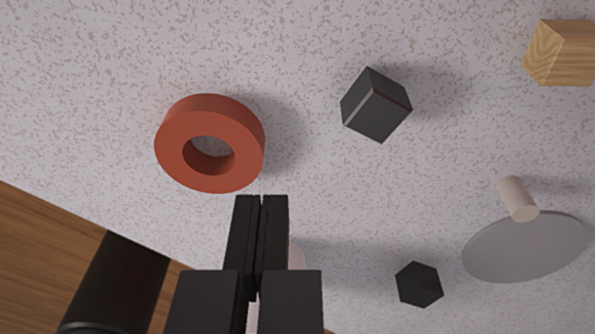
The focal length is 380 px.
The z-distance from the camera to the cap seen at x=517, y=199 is 244 millimetres.
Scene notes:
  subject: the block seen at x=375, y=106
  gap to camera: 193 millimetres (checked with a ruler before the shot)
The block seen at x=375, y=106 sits 193 millimetres from the camera.
